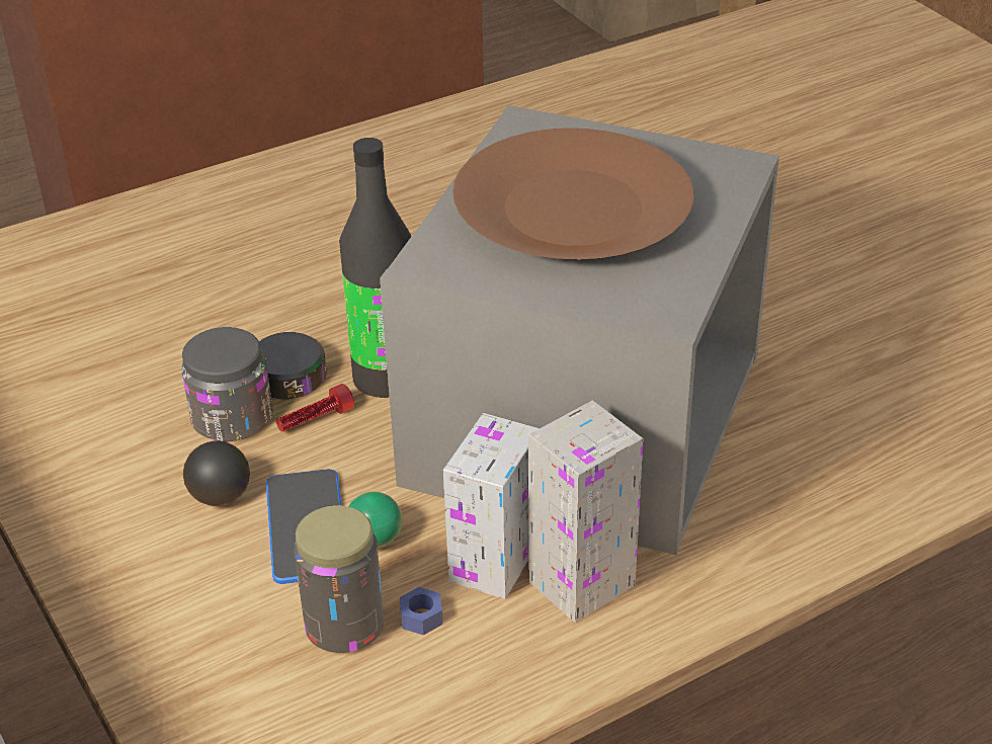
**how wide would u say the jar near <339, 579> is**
approx. 0.2ft

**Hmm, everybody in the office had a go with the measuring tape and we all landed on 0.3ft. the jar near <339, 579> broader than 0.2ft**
yes

